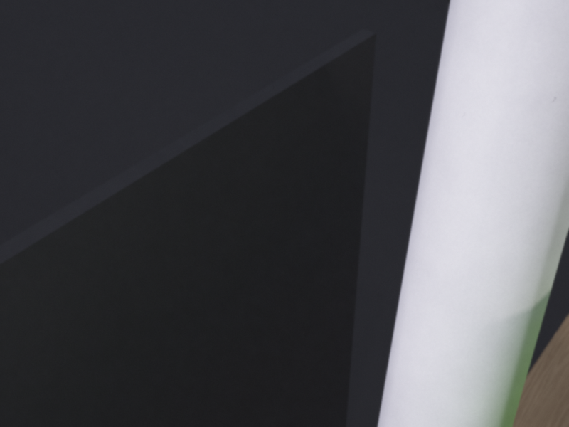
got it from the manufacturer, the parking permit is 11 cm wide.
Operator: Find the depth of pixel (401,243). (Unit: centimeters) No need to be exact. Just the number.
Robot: 197
